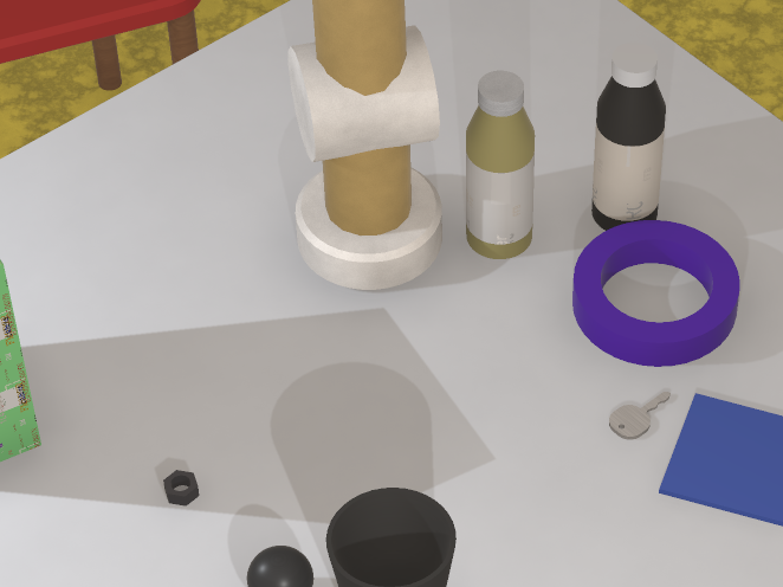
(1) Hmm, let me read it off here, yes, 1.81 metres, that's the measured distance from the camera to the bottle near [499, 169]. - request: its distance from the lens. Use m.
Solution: 1.81 metres.
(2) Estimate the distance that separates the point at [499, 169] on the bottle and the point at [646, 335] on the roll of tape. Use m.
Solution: 0.16 metres.
